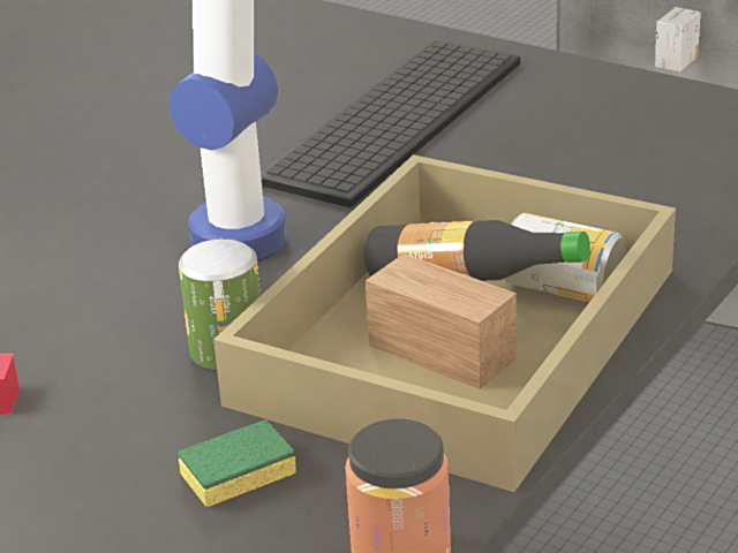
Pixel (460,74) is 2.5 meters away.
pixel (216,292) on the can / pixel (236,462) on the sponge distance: 0.22 meters
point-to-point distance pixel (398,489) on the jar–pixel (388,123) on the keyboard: 0.98 meters
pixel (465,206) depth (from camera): 2.11 meters
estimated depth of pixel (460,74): 2.5 meters
